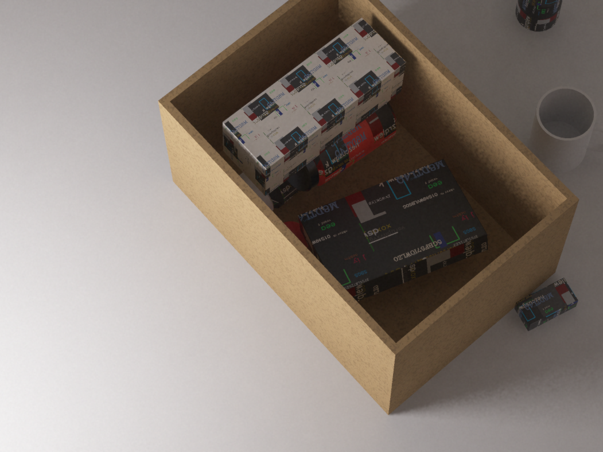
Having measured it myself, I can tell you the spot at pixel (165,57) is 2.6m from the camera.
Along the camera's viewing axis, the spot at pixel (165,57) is 2.6m out.
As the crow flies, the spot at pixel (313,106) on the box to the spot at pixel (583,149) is 0.4m.
